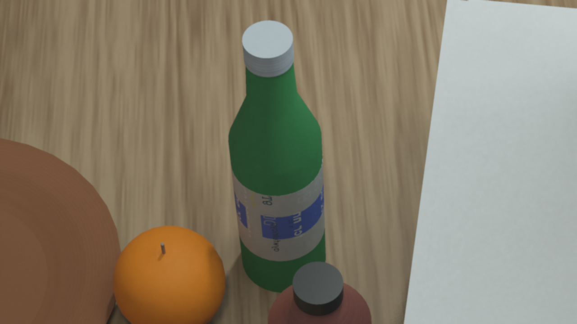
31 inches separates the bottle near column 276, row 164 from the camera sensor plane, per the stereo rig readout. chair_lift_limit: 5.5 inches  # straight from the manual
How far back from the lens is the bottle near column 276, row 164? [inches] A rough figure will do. 31 inches
